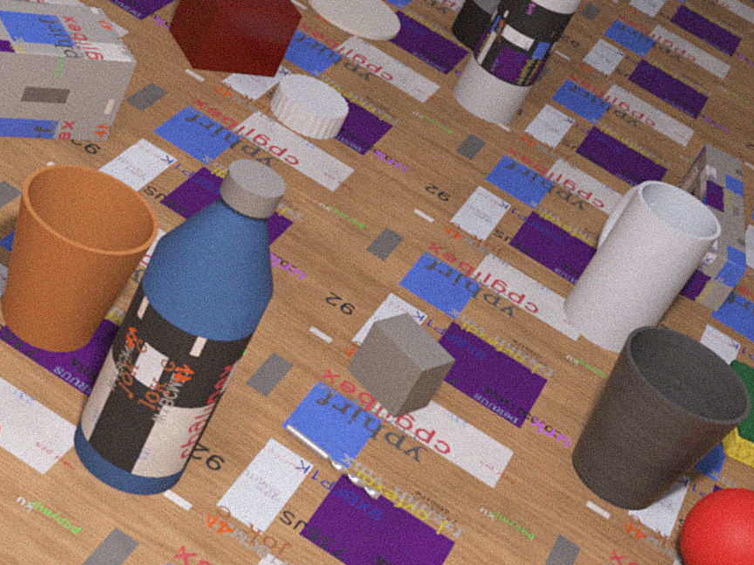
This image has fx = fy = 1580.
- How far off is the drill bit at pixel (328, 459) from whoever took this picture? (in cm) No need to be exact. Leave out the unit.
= 95
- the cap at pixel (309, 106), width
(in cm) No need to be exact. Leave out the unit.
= 6
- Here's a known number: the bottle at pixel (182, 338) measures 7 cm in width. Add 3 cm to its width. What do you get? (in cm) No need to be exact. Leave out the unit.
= 10
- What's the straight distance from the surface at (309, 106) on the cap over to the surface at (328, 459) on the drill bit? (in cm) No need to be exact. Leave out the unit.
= 42
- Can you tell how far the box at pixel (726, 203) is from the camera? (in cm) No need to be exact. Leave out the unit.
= 146
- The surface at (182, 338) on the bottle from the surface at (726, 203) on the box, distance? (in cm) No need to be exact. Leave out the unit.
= 76
